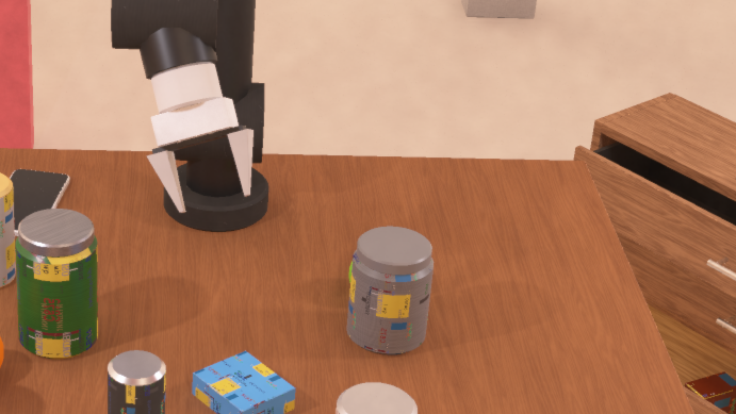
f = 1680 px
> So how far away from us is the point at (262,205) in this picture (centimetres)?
about 201 centimetres
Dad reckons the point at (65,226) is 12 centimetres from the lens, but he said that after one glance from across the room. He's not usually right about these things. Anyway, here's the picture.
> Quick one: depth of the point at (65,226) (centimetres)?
about 170 centimetres
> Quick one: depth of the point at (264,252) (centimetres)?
about 196 centimetres
